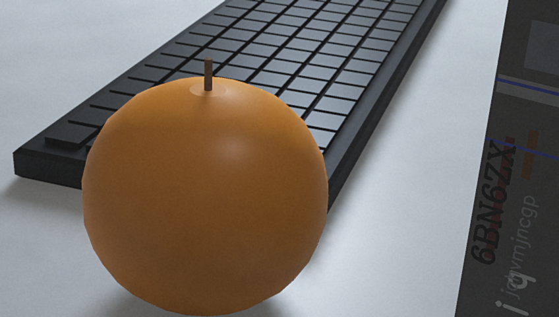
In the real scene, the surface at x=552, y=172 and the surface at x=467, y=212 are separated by 0.132 metres, point to point.
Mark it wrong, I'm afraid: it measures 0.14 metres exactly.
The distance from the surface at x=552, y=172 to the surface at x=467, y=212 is 0.14 metres.
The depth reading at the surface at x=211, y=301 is 0.28 metres.
